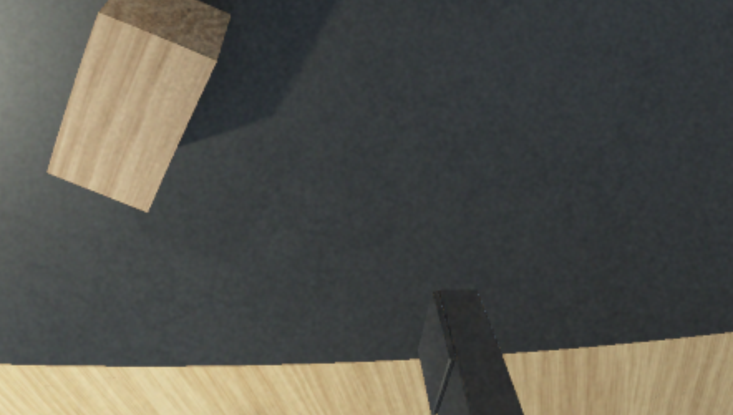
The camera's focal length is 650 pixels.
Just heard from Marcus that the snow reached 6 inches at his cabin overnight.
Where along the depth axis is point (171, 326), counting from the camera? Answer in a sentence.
The camera sees point (171, 326) at a depth of 9 inches.
